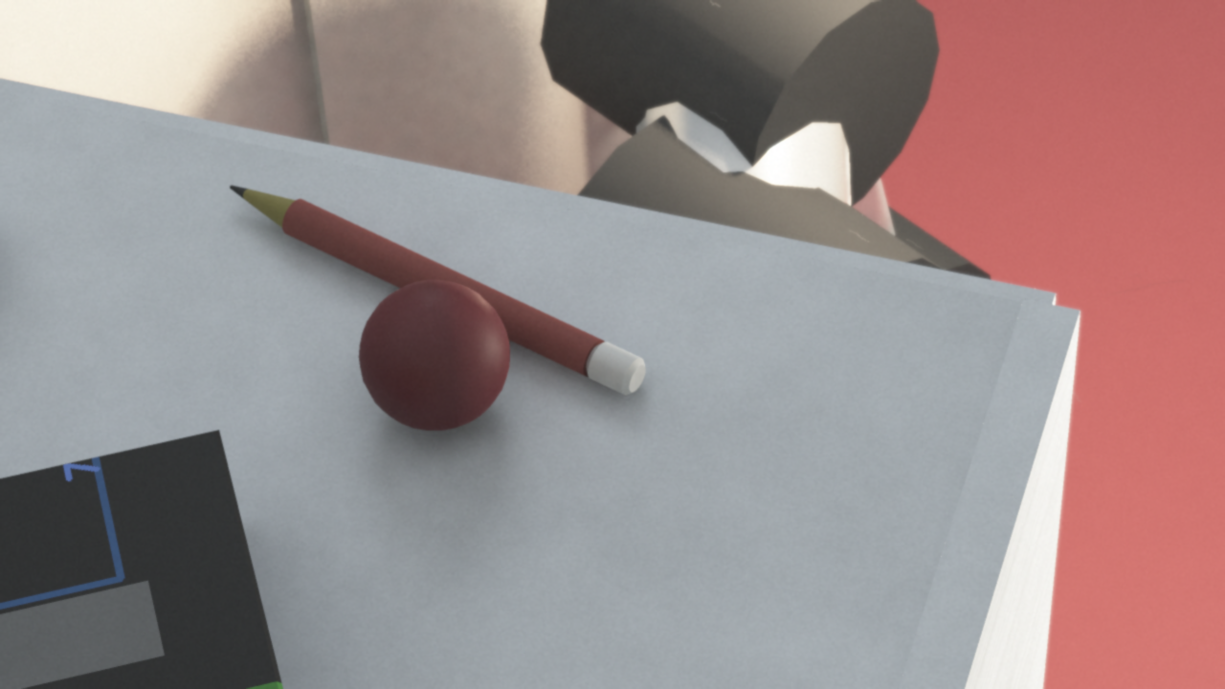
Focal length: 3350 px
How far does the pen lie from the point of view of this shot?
~63.5 cm
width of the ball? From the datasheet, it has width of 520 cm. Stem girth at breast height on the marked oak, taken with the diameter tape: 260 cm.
520 cm can't be right. It looks like about 2.7 cm.
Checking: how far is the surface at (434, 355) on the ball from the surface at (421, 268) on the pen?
~4.1 cm
